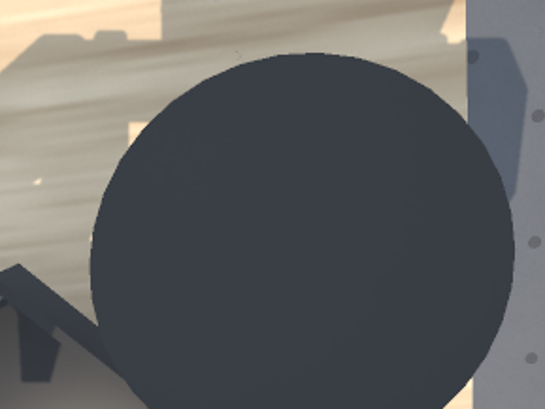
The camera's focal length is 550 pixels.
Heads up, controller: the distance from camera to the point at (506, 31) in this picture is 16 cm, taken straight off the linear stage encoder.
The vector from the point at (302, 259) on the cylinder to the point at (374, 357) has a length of 1.6 cm.
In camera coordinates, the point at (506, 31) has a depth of 16 cm.
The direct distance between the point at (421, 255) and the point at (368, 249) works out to 0.7 cm.
